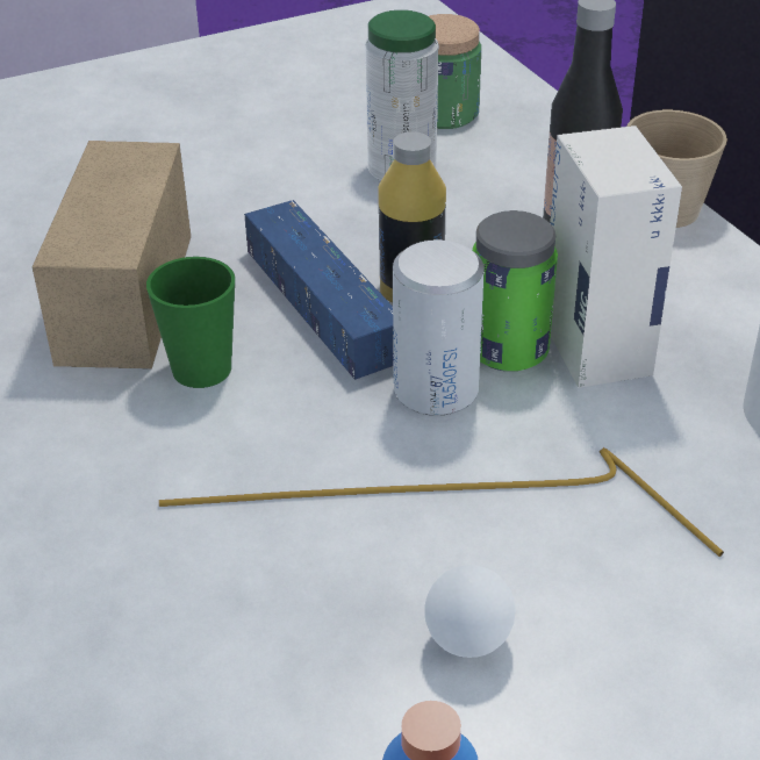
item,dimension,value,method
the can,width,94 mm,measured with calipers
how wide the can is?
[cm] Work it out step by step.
Actual size = 9.4 cm (given)
Answer: 9.4 cm
